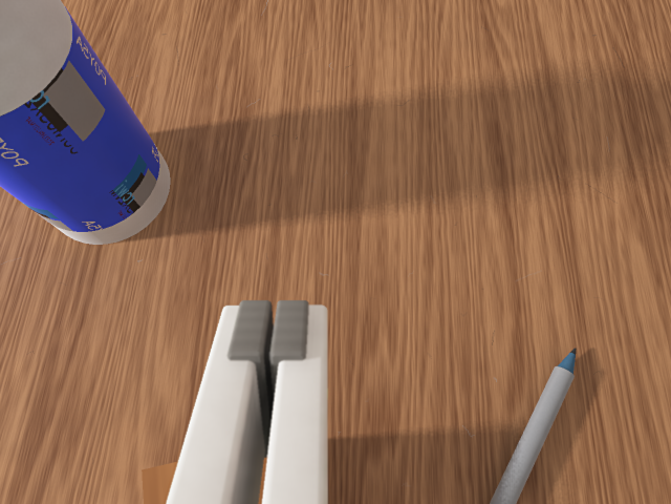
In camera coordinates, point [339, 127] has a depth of 25.8 cm.
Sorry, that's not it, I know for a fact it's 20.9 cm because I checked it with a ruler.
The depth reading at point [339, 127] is 20.9 cm.
